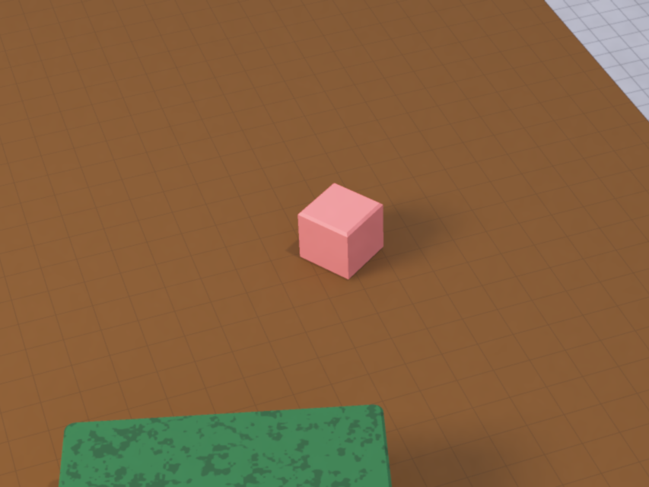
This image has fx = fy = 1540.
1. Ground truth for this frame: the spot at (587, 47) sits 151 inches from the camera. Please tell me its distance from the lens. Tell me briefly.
That's 151 inches.
